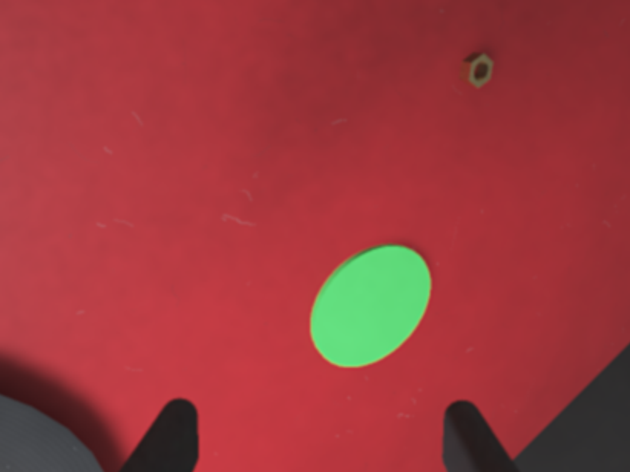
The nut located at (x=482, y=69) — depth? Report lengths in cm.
around 29 cm

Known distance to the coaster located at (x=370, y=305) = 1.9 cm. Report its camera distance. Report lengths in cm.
1.9 cm can't be right. It looks like about 33 cm.

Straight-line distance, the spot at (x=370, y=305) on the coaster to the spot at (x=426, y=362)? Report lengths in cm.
around 10 cm

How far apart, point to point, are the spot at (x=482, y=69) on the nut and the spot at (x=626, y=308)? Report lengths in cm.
around 36 cm

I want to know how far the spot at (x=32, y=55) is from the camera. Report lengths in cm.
around 19 cm

